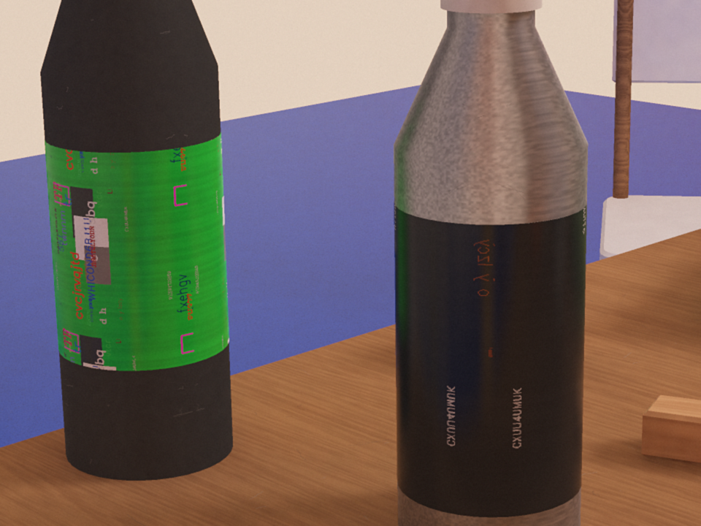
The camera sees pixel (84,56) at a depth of 21.6 inches.
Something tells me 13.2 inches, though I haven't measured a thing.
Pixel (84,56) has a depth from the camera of 21.6 inches.
